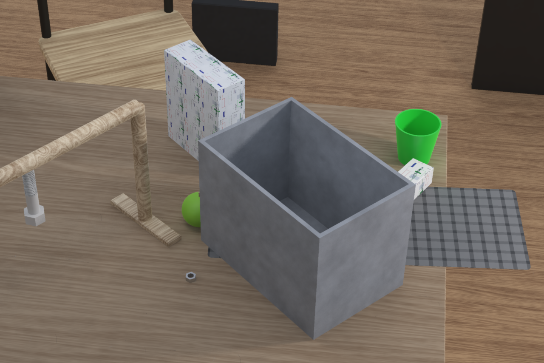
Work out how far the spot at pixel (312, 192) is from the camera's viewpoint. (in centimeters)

~198 cm

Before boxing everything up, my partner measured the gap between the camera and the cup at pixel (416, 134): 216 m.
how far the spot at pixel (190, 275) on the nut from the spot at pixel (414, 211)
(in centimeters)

~43 cm

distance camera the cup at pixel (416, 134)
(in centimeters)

I think there's been a mix-up: it looks like 216 cm, not 216 m.

